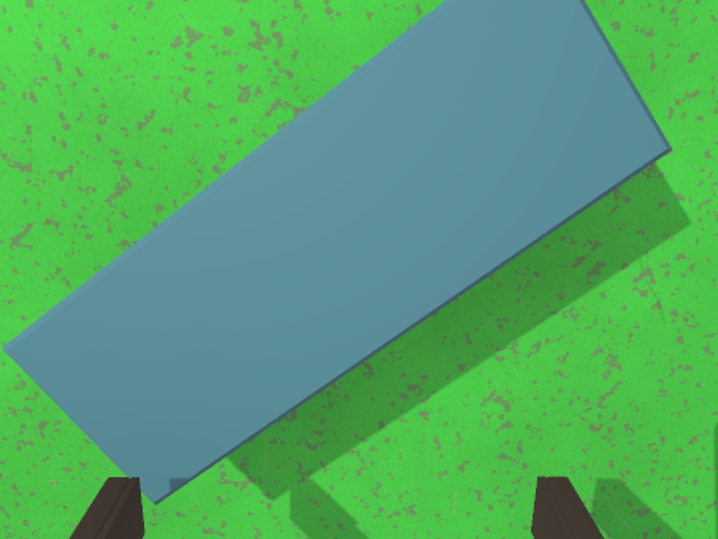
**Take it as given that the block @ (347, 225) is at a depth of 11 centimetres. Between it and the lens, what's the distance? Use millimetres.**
110 millimetres.

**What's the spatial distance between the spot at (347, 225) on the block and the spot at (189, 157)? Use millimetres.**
54 millimetres.

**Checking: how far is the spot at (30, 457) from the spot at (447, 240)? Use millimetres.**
138 millimetres.

